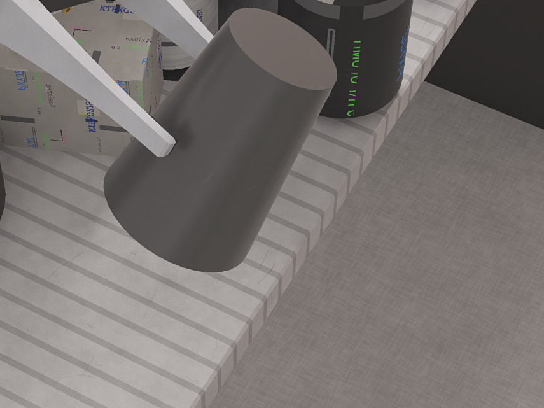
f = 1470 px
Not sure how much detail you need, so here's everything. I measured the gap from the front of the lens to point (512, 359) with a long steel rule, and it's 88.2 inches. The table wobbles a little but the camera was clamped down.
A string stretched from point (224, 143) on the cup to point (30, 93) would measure 20.1 inches.
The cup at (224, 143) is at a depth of 27.9 inches.
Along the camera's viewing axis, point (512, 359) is 88.2 inches out.
